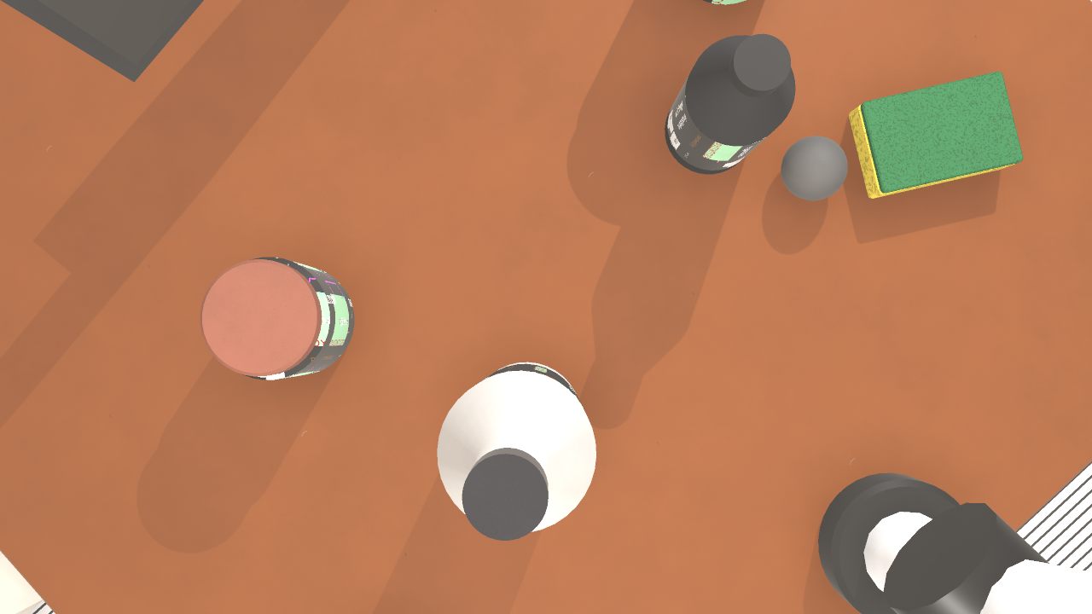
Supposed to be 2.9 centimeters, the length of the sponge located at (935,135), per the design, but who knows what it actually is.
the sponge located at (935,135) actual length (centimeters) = 10
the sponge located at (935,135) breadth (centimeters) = 6.3
